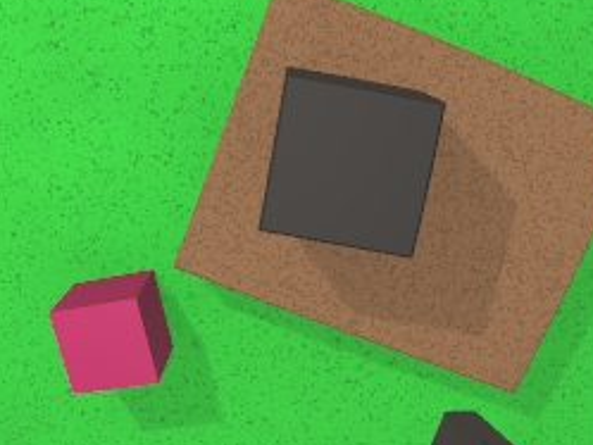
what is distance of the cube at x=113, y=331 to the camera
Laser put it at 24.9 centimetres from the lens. 24.9 centimetres
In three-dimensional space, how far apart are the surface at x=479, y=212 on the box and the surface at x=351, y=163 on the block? 6.8 centimetres
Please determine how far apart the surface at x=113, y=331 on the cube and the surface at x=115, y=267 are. 3.5 centimetres
